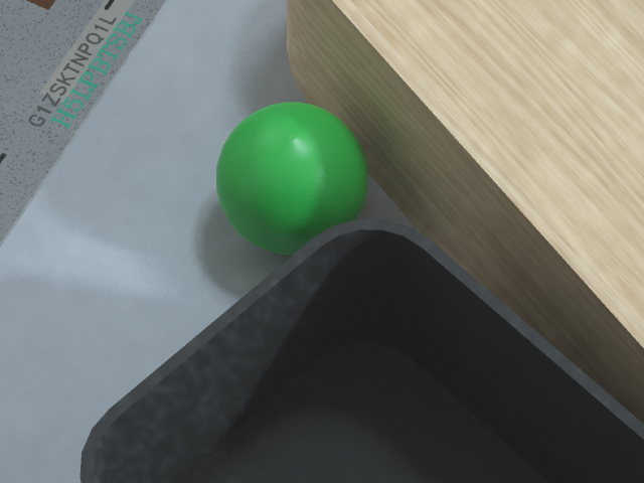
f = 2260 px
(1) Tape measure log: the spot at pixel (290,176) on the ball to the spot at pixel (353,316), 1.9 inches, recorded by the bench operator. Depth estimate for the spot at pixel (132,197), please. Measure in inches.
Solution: 29.7
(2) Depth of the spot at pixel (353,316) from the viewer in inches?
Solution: 27.9
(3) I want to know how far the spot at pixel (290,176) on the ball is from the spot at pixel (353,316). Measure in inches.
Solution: 1.9
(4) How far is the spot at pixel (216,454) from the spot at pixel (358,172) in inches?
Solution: 3.9
